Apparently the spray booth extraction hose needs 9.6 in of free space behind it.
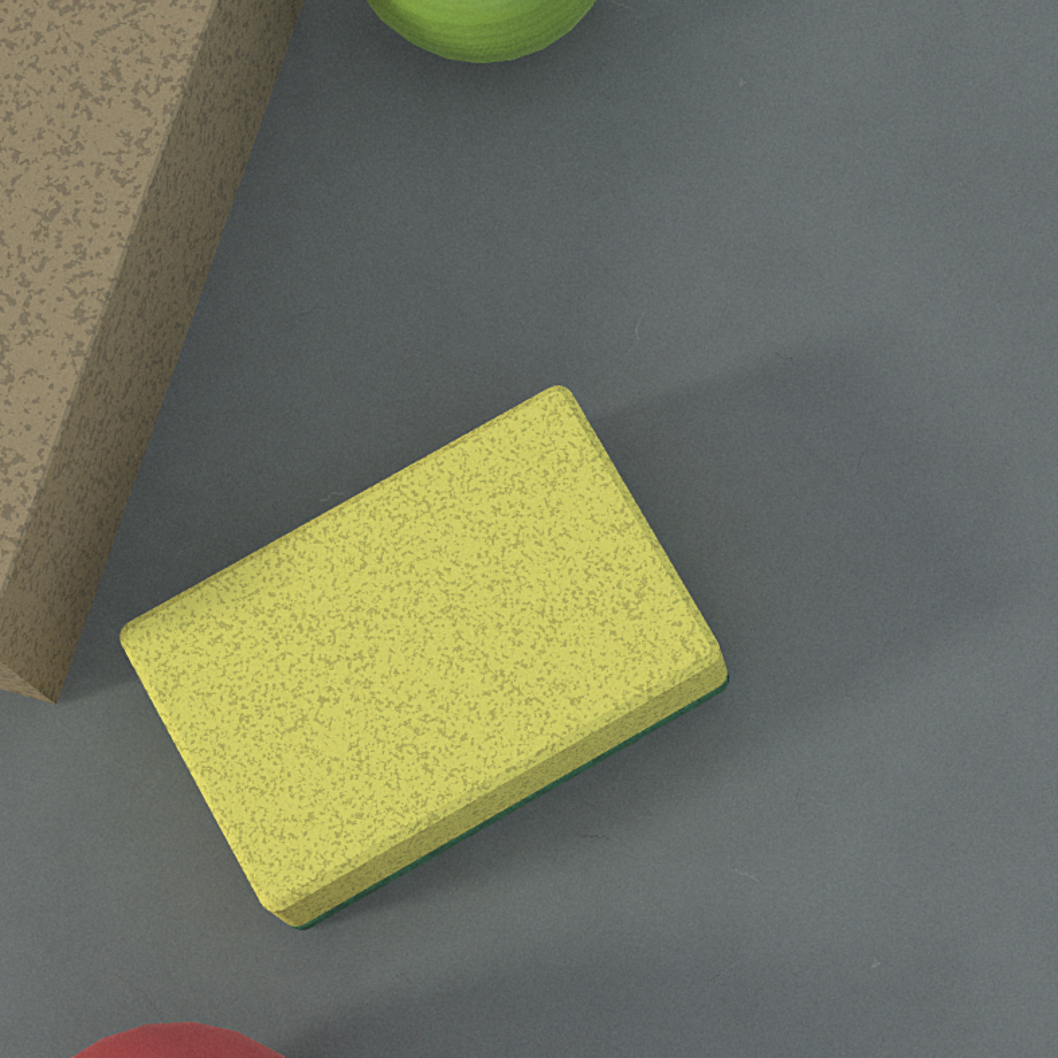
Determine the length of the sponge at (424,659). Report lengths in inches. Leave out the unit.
4.4

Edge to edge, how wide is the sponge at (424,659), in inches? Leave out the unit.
3.1

